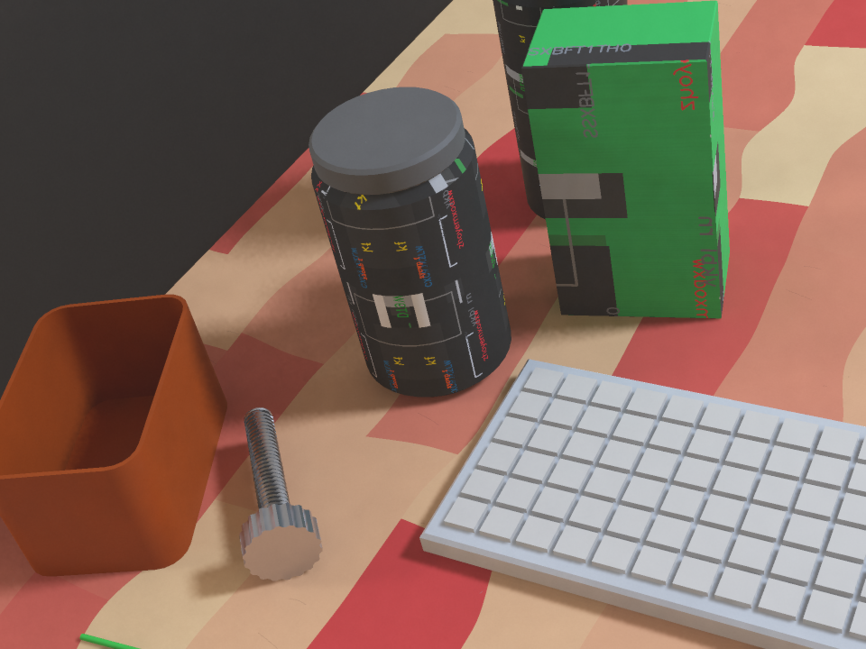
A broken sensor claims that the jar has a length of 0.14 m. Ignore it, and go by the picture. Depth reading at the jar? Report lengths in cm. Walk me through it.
Real size ≈ 16.6 cm
Edge pixels: (378, 90), (439, 396)
Size in pixels = √((439 - 378)² + (396 - 90)²) = 312 px
Focal length ≈ 1290 px
Depth = focal length · real size / size in pixels = 1290 · 16.6 / 312 = 68.6 cm
